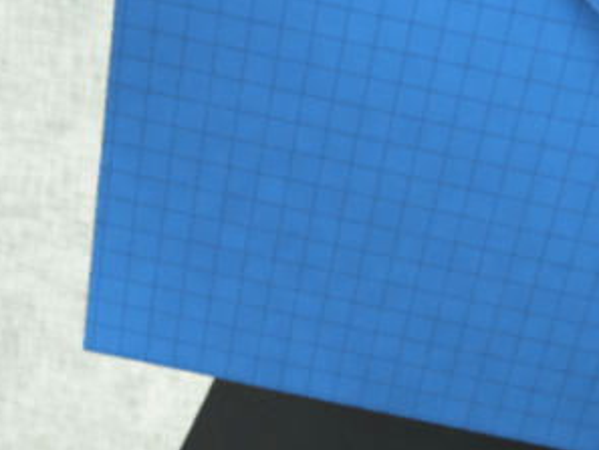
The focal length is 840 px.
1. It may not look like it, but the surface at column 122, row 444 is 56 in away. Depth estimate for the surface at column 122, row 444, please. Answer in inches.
56 in.
